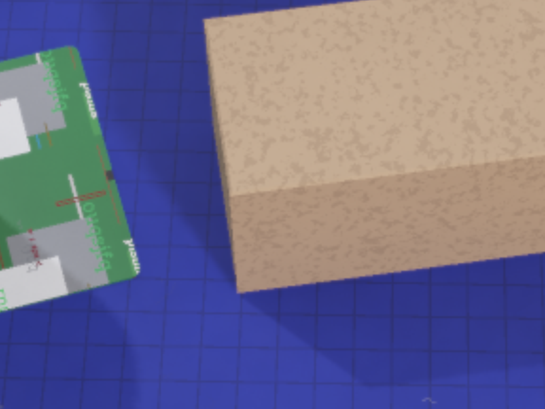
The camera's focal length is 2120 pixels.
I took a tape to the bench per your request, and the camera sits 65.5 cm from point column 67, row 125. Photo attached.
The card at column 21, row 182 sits 64.5 cm from the camera.
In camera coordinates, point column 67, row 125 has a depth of 65.5 cm.
